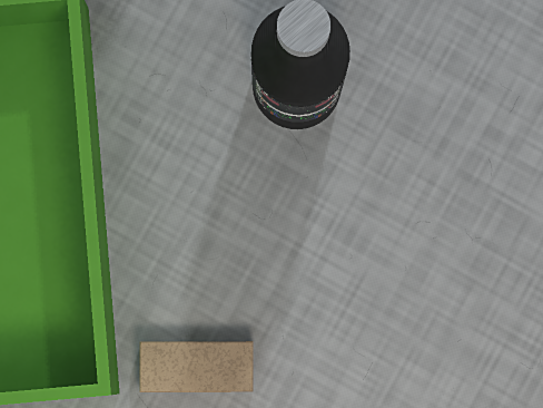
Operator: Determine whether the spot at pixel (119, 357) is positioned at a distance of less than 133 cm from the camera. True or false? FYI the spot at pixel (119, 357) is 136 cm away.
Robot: false
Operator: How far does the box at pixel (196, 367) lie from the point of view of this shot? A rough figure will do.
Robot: 134 cm
